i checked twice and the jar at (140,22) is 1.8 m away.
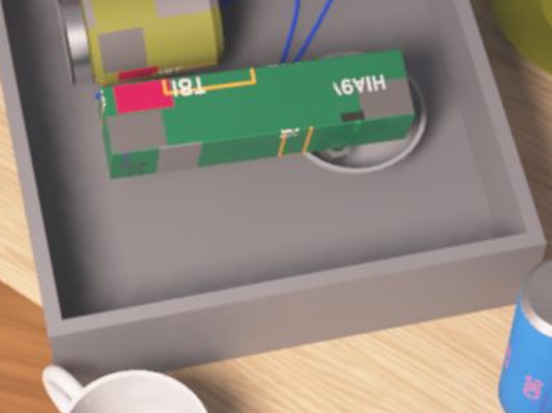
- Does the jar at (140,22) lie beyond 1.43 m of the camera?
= Yes.
